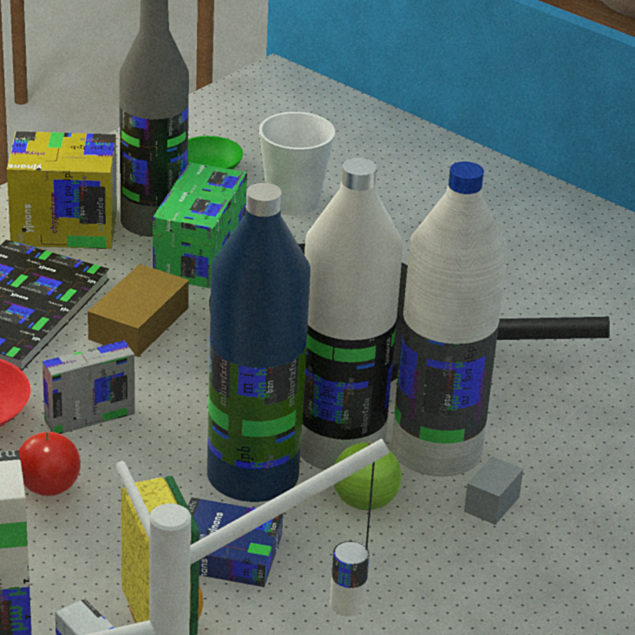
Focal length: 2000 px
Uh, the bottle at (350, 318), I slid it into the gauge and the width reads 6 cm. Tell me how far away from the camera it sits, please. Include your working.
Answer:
Physical span = 6.0 cm, as given
Edge pixels: (308, 313), (396, 315)
Apparent span = sqrt((396 - 308)^2 + (315 - 313)^2) = 88 px
Distance = focal length * physical span / apparent span = 2000 * 6.0 / 88 = 136.4 cm
